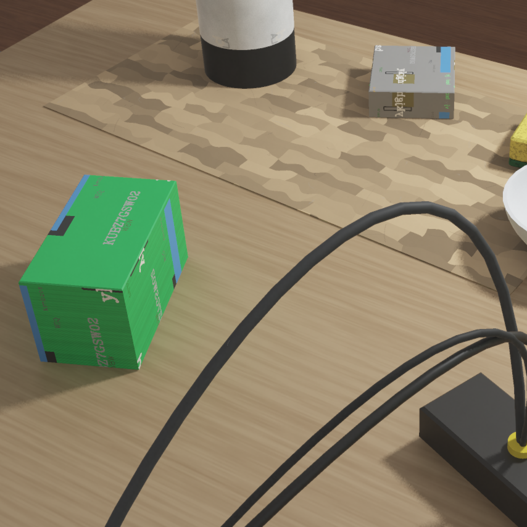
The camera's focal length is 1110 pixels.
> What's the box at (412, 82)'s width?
75 mm
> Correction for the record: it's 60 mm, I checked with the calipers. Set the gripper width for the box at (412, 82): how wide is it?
60 mm
